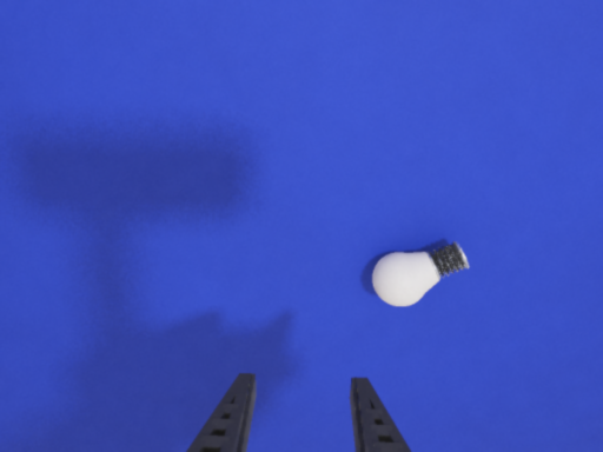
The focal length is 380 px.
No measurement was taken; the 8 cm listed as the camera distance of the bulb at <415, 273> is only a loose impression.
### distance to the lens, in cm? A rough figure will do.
Around 16 cm.

